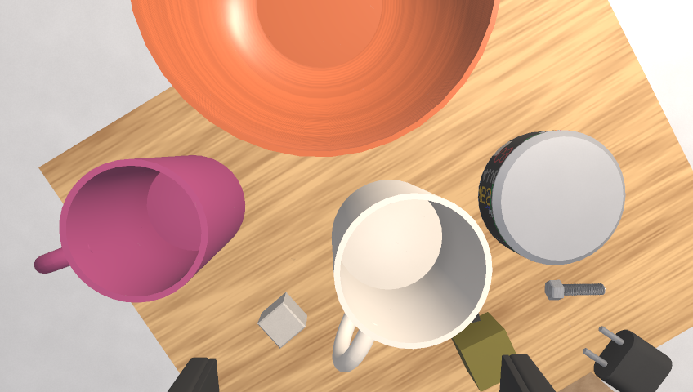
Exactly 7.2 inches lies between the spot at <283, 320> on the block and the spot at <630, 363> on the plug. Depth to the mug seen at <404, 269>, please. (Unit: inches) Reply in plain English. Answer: 9.6 inches from the camera.
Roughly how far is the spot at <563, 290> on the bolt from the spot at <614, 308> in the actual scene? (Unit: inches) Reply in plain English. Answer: I get 1.5 inches.
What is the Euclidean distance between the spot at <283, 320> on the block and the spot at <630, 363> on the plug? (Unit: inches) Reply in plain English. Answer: 7.2 inches
